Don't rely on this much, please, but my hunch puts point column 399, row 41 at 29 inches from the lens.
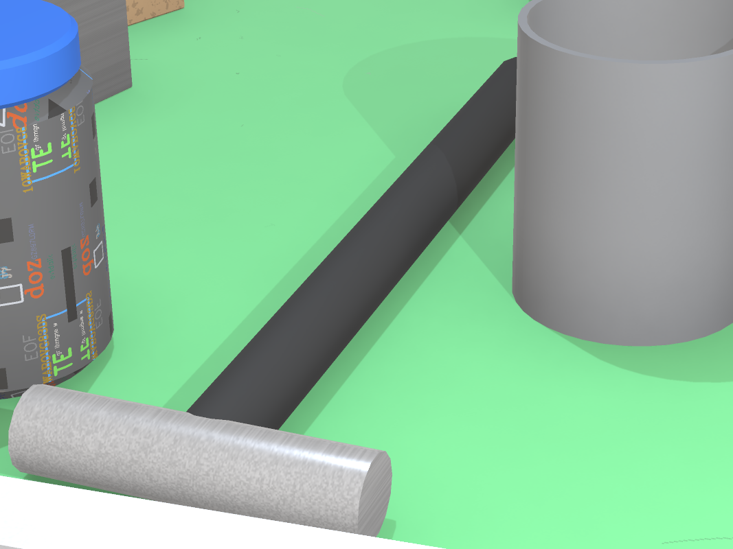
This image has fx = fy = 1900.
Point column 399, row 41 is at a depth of 35.4 inches.
